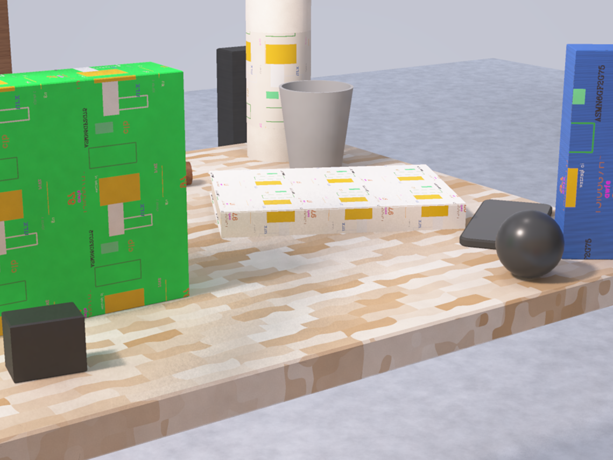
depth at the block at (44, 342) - 77.1 cm.
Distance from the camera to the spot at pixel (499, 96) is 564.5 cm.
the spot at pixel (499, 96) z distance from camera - 564.5 cm.
